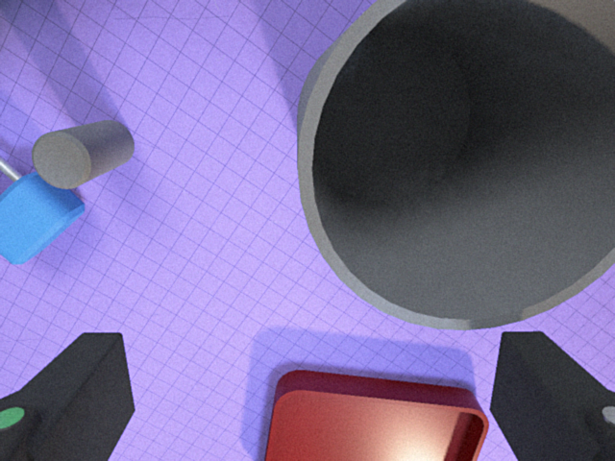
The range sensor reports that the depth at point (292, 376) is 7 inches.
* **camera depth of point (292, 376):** 7 inches
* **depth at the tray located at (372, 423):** 7.5 inches
